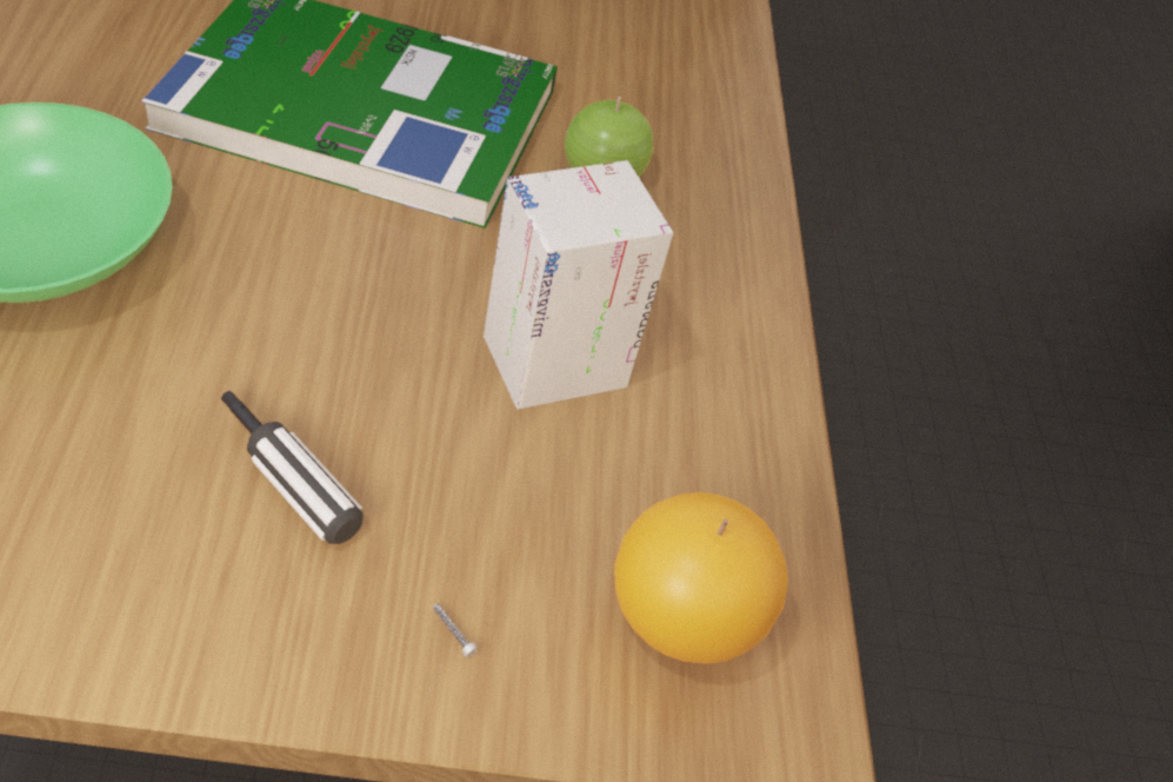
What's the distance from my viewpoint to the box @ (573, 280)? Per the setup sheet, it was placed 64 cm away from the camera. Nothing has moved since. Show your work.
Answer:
Distance from the camera: about 64.0 cm (from the question)
Answer: 64.0 cm
